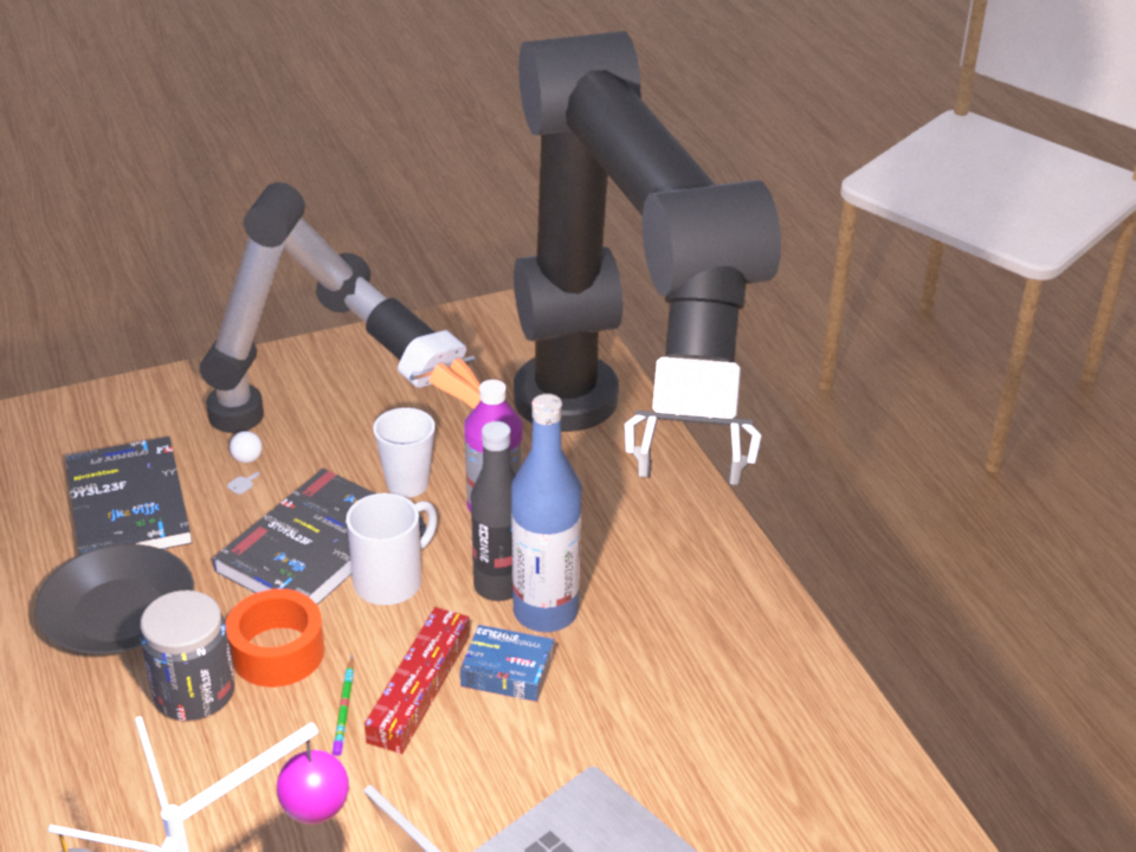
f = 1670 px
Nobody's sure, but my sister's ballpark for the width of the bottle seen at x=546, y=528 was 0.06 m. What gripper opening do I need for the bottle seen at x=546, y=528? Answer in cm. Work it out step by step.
Depth ~ 180.4 cm
Edge pixels: (512, 512), (580, 512)
Apparent span = 580 - 512 = 68 px
True span = depth * apparent span / focal length = 180.4 * 68 / 1670 = 7.3 cm
